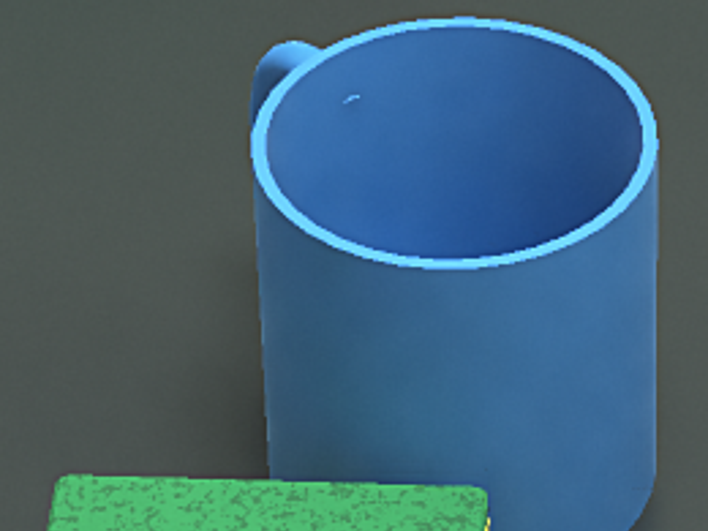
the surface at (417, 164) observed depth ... 124 cm.
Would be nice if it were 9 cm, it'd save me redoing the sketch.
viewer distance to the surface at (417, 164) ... 124 cm.
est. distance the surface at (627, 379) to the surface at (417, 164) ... 8 cm.
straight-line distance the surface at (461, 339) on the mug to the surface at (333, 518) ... 5 cm.
